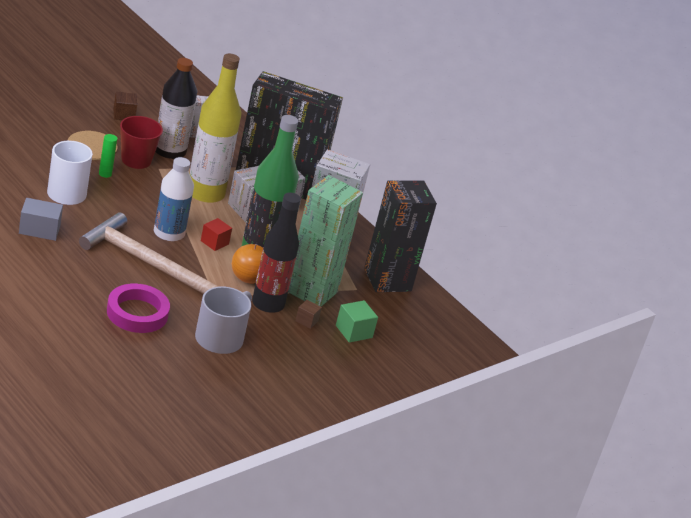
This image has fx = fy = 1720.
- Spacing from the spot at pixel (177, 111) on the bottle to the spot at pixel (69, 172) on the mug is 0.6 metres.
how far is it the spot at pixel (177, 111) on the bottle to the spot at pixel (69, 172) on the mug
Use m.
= 0.6
